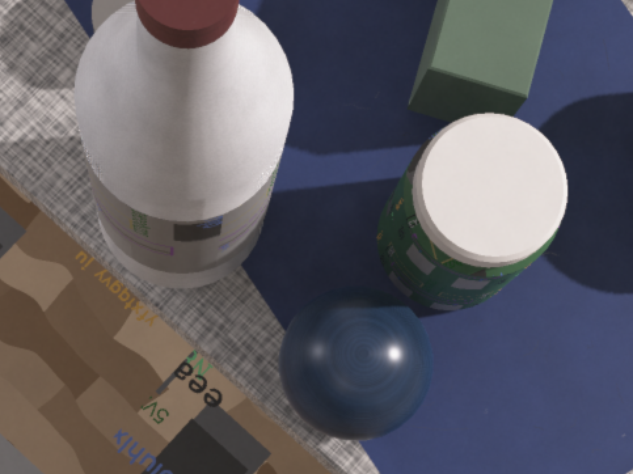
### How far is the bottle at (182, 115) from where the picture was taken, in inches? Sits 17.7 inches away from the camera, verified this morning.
17.7 inches

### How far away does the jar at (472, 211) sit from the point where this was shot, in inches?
21.7 inches

